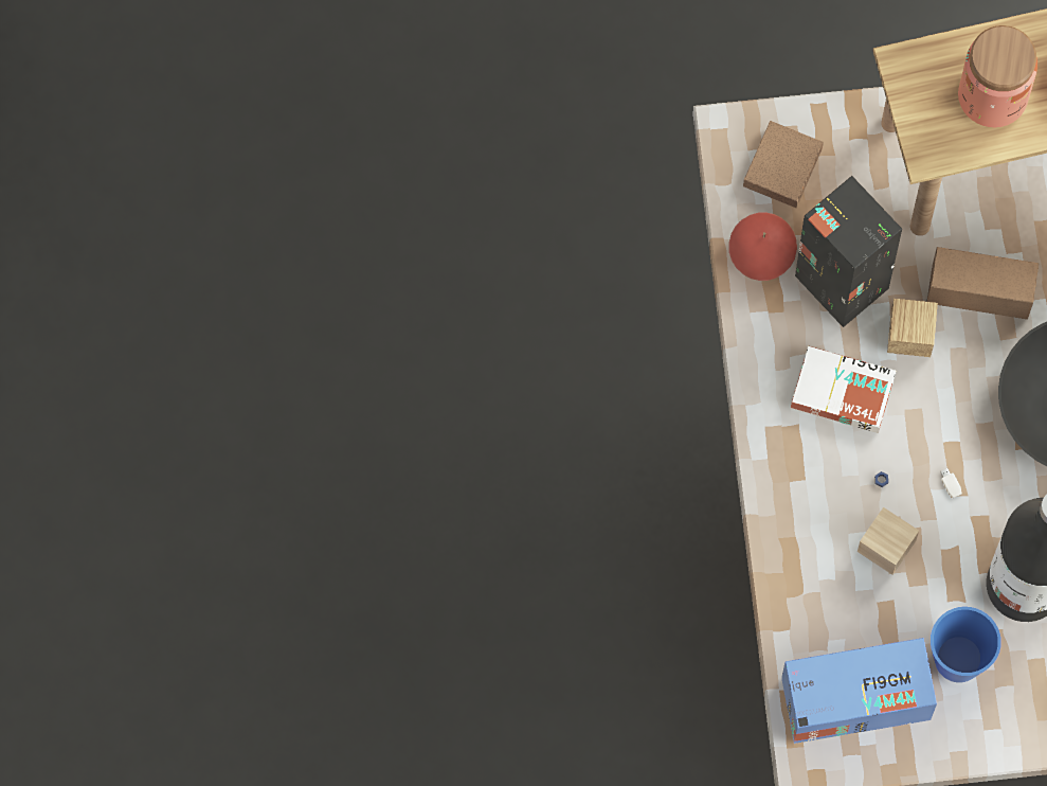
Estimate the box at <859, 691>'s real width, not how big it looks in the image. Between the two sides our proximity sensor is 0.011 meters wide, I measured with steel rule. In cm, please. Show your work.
Distance ≈ 389.4 cm
Edges: (852, 650), (865, 730)
Apparent size = sqrt((865 - 852)^2 + (730 - 650)^2) = 81 px
Focal length ≈ 4110 px
Actual size = distance * apparent size / focal length = 389.4 * 81 / 4110 = 7.7 cm
